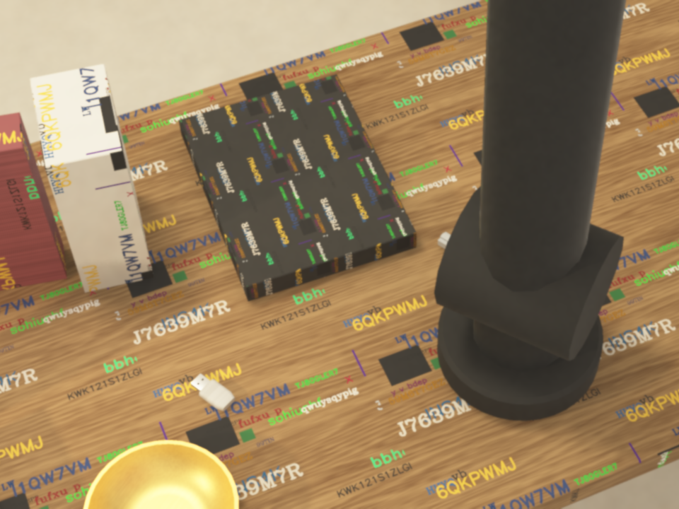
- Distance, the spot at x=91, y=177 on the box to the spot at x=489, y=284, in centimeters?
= 32.5
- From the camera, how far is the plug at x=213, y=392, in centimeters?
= 114.7
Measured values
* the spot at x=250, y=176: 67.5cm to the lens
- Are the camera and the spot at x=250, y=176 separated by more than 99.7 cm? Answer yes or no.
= no
